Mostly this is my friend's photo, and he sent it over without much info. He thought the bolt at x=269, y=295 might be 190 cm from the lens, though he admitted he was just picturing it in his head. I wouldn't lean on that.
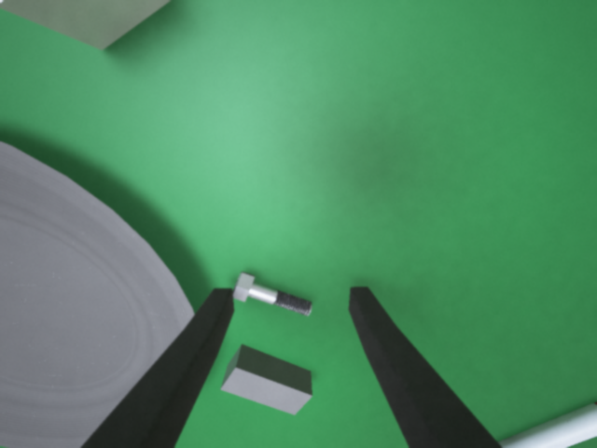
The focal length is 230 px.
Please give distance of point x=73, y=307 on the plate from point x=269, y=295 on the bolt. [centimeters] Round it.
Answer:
11
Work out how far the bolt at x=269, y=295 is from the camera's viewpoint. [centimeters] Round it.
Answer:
11
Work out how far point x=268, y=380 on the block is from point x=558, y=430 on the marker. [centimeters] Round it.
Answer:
21
